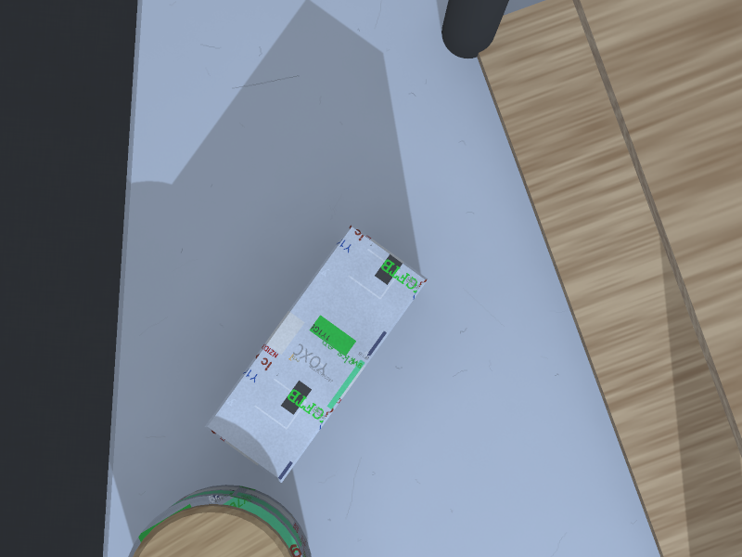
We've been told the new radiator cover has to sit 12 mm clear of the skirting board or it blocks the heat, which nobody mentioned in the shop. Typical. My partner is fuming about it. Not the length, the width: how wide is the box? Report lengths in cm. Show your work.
Distance ≈ 77.8 cm
Endpoints: (278, 325), (355, 381)
Size in pixels = √((355 − 278)² + (381 − 325)²) = 95 px
Focal length ≈ 2240 px
Physical size = distance × size in pixels ÷ focal length = 77.8 × 95 ÷ 2240 = 3.3 cm
